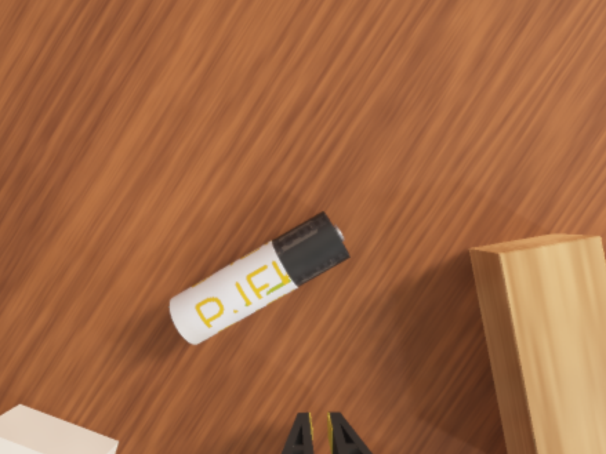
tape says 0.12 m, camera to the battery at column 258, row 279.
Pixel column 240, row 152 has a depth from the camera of 0.137 m.
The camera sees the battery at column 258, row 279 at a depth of 0.12 m.
